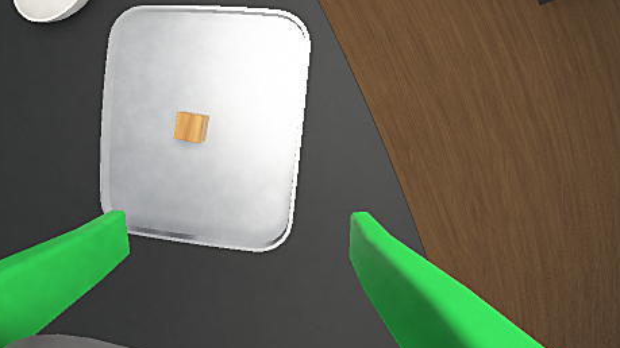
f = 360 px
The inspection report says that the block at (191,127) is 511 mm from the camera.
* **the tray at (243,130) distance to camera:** 556 mm
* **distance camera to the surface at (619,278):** 2030 mm
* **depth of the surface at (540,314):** 2017 mm
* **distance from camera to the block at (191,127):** 511 mm
